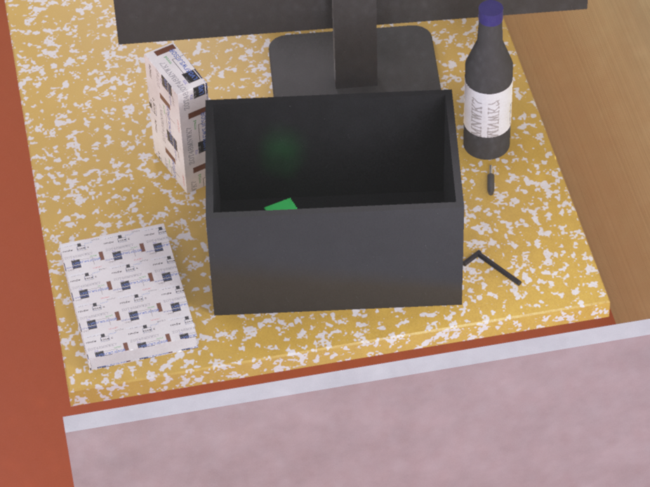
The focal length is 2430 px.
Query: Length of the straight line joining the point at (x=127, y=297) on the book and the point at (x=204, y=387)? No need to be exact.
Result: About 0.8m.
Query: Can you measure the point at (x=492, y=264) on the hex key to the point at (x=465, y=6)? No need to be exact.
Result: Roughly 0.4m in a straight line.
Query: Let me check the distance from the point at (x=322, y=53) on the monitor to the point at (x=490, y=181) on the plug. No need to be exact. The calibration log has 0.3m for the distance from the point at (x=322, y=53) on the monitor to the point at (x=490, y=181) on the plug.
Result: It comes to 0.3m.
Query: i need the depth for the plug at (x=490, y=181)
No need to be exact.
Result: The camera is 2.8m from the plug at (x=490, y=181).
